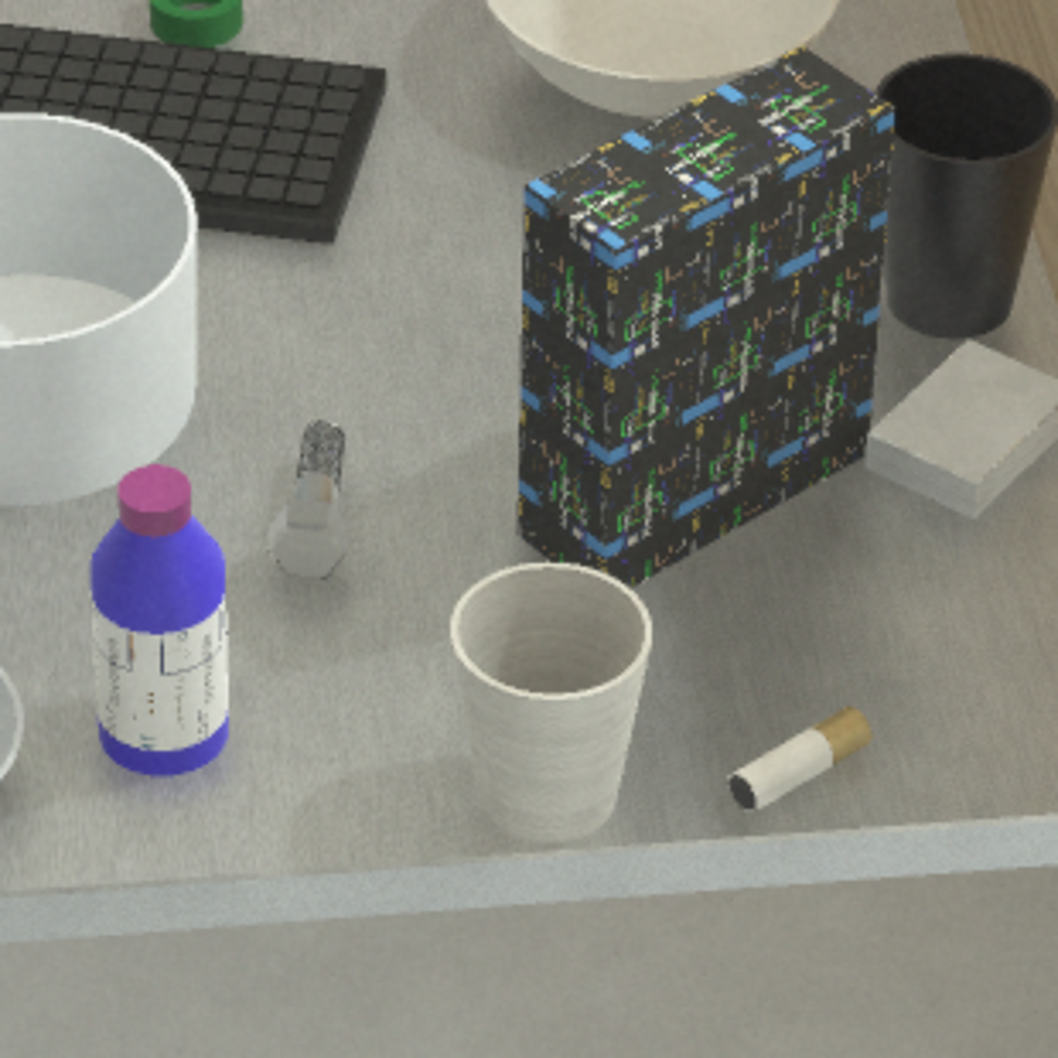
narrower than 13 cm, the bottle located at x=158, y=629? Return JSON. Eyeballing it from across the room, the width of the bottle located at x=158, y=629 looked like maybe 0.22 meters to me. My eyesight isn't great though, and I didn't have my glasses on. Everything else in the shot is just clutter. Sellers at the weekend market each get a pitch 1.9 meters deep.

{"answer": true}

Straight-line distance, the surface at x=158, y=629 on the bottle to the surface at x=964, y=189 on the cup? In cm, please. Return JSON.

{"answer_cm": 45}

